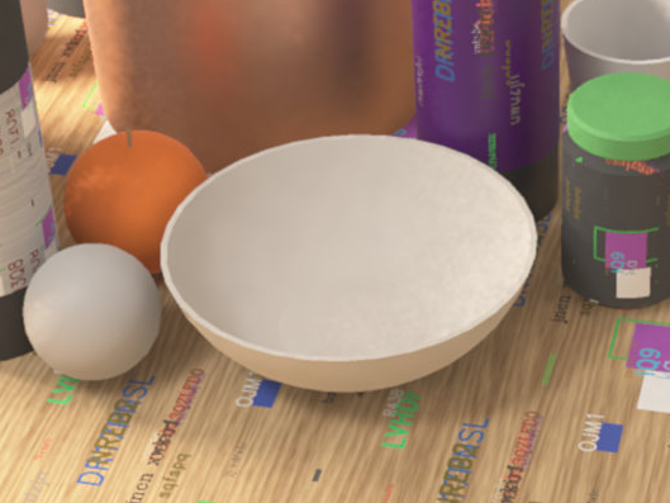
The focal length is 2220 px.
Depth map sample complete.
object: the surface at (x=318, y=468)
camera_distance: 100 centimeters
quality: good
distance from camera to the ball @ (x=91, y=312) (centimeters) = 101.6
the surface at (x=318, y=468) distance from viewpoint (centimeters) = 100
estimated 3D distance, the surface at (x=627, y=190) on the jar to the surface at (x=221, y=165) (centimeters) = 25.2
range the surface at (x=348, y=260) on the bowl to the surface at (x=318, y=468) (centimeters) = 14.7
